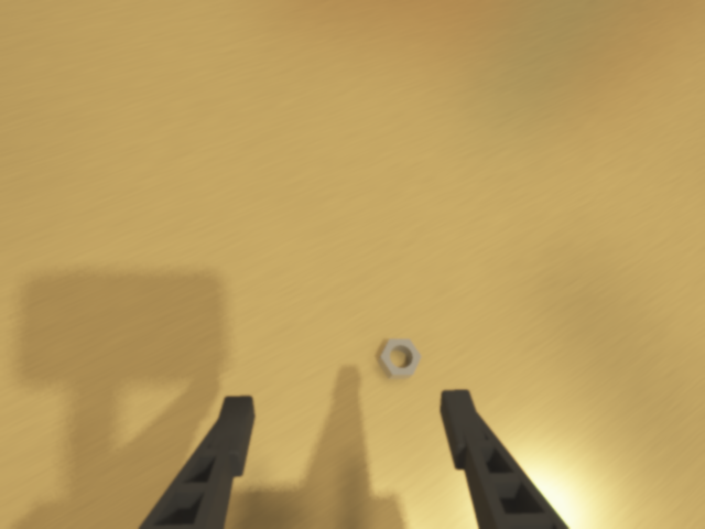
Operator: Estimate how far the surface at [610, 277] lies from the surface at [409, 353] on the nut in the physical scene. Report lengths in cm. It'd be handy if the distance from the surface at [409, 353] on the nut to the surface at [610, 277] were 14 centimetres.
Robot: 12.3 centimetres
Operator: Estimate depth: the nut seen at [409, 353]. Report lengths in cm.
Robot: 22.6 centimetres
